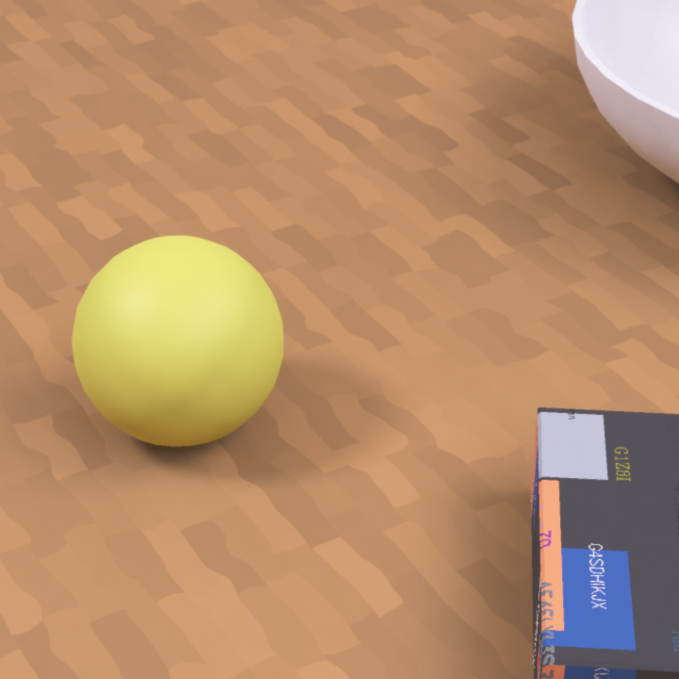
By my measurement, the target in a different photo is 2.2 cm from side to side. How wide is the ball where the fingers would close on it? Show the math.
Depth ~ 45.1 cm
Edge pixels: (103, 416), (252, 267)
Apparent size = sqrt((252 - 103)**2 + (416 - 267)**2) = 211 px
Focal length ~ 1720 px
Real size = depth * apparent size / focal length = 45.1 * 211 / 1720 = 5.5 cm
